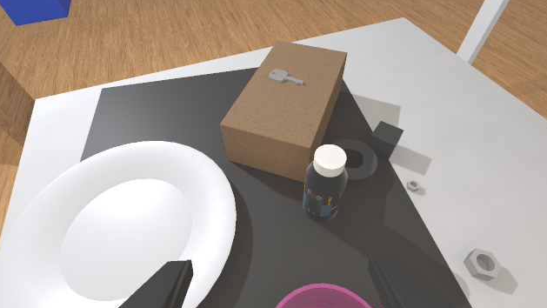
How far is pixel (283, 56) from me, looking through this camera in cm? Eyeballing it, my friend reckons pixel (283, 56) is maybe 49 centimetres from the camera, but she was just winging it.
42.1 centimetres
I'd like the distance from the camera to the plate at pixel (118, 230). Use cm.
32.8 centimetres
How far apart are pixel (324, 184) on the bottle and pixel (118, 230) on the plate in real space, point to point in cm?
24.2 centimetres
